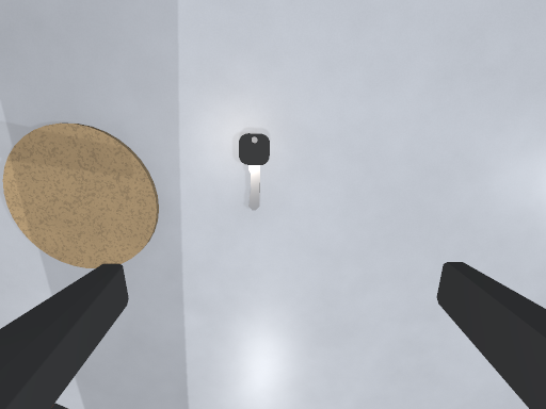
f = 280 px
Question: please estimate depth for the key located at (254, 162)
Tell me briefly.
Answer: The distance between the lens and the key located at (254, 162) is 0.178 m.

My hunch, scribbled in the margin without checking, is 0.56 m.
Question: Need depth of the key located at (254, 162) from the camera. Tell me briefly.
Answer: Measured from the camera, the key located at (254, 162) is 0.178 m away.

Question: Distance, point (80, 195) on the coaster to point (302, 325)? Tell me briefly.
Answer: Taking depth into account, point (80, 195) on the coaster and point (302, 325) are 0.186 m apart.

